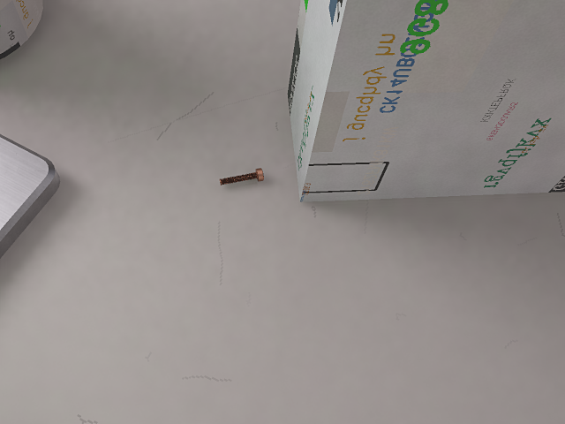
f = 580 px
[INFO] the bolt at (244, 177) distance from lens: 9.7 inches
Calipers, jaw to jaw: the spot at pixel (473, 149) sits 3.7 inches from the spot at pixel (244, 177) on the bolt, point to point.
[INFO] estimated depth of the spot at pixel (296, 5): 11.9 inches
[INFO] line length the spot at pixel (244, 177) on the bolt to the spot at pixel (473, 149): 3.7 inches
